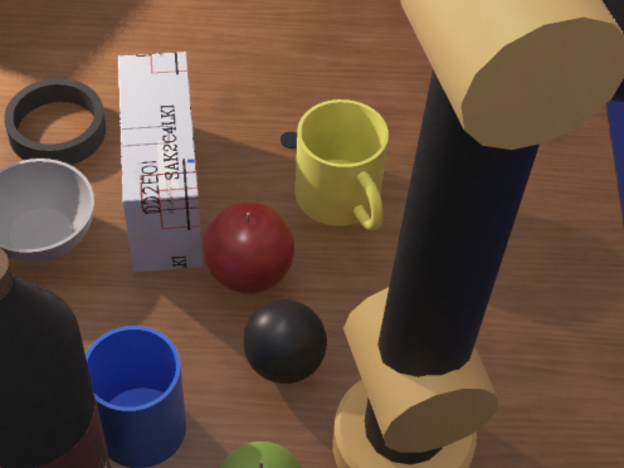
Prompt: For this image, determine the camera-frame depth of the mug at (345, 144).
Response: 1061 mm

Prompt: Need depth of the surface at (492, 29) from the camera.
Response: 513 mm

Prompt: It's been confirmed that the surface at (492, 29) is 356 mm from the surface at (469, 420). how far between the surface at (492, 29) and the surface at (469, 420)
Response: 356 mm

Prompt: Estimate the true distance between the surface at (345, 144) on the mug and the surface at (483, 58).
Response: 550 mm

